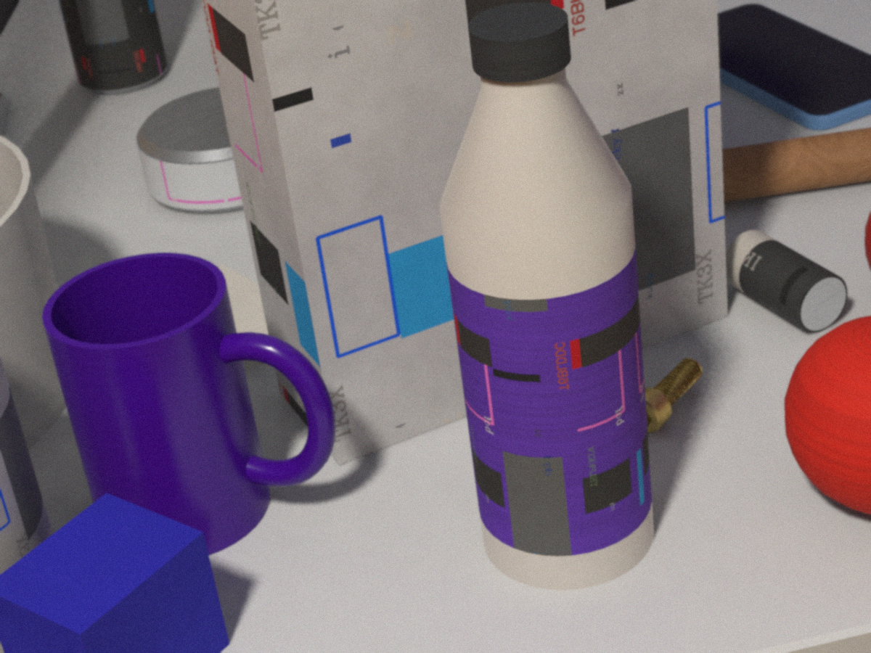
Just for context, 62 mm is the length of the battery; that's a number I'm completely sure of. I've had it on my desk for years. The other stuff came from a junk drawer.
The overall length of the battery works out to 62 mm.
